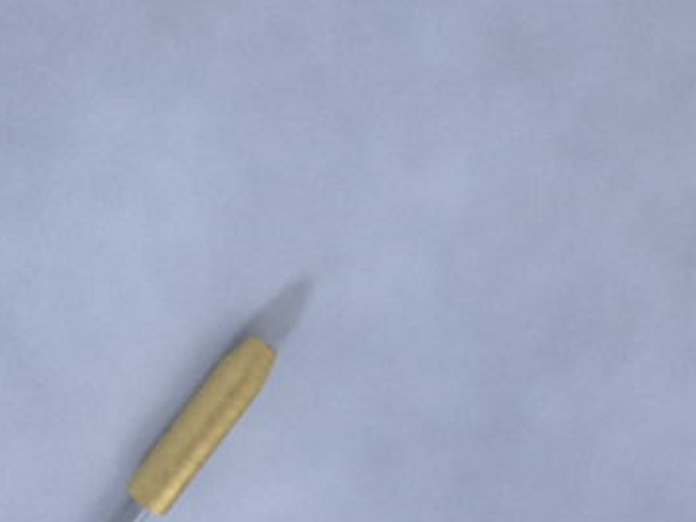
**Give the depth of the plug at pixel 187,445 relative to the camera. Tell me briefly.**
15 cm.

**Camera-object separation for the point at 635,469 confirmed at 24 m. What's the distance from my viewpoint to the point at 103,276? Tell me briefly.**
14 cm or so.

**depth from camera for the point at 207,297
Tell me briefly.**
Close to 16 cm.

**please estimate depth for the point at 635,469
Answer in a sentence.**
24 m can't be right. It looks like about 24 cm.

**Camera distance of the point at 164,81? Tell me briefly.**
Around 14 cm.

